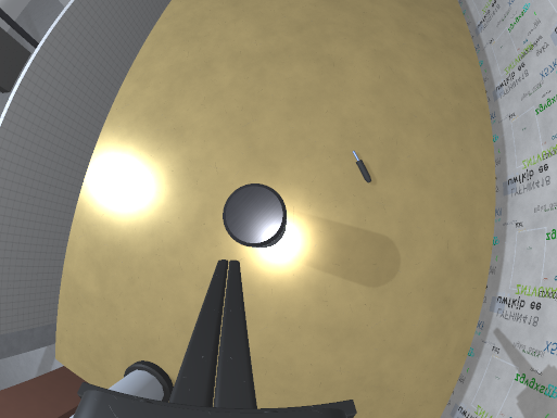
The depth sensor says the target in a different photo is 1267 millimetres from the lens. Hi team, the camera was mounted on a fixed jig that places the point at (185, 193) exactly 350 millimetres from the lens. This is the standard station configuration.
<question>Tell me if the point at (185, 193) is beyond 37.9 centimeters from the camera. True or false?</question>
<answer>false</answer>
